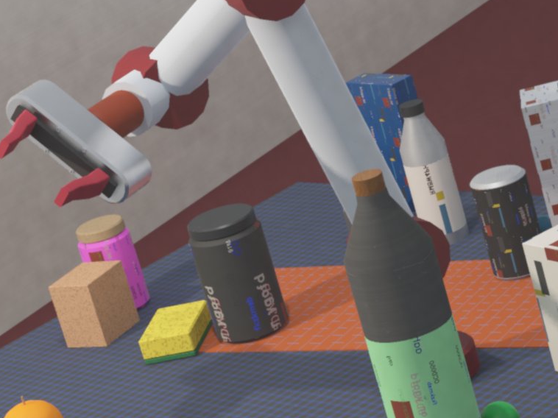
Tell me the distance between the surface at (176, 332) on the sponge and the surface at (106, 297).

0.16 meters

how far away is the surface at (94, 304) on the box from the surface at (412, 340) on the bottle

0.76 meters

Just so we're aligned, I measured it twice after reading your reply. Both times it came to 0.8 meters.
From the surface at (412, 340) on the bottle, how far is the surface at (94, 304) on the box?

0.8 meters

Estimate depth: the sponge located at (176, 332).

2.98 meters

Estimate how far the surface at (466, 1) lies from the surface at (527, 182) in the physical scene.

5.21 meters

